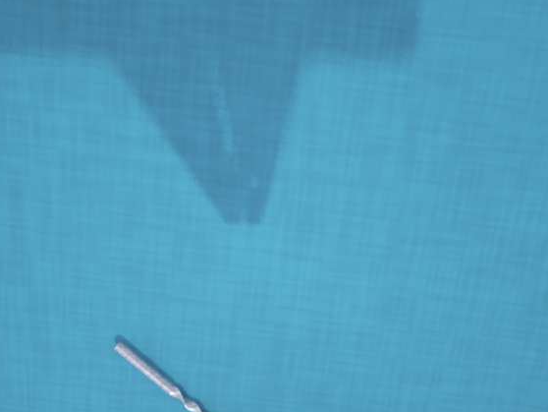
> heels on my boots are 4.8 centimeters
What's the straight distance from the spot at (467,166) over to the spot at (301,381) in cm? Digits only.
8.3
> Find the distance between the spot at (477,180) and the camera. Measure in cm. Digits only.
13.7
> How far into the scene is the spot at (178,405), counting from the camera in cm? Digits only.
15.3
